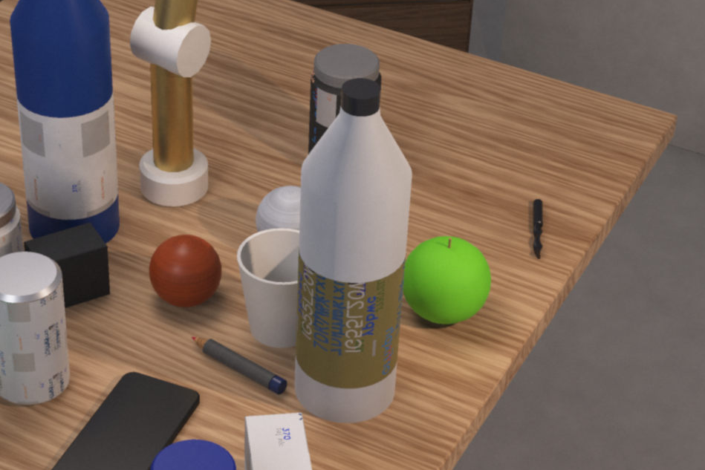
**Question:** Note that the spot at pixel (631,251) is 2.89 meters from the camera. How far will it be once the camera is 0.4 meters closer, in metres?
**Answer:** 2.49 meters

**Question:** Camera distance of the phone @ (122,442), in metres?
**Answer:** 1.32 meters

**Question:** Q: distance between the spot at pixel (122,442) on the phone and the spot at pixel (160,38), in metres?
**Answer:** 0.37 meters

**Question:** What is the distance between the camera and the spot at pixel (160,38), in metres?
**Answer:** 1.48 meters

